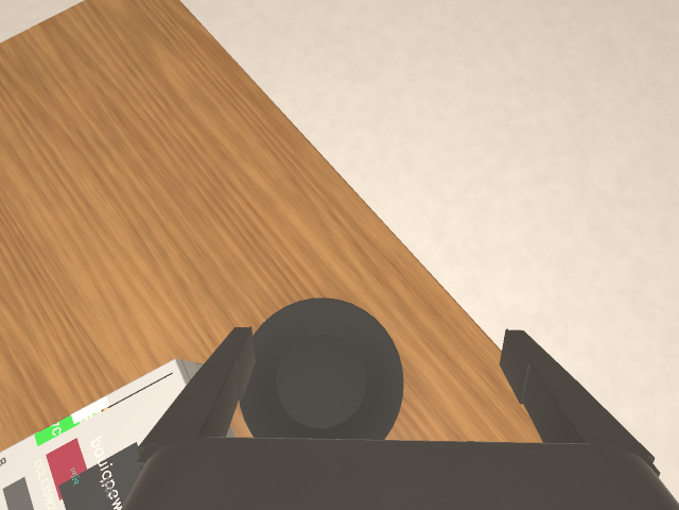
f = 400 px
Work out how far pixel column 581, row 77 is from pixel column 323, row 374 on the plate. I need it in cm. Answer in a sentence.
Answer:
The segment joining pixel column 323, row 374 on the plate and pixel column 581, row 77 has a length of 190.8 centimeters.
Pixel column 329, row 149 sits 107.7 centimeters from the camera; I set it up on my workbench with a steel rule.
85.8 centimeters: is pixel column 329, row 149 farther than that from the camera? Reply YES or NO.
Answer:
YES
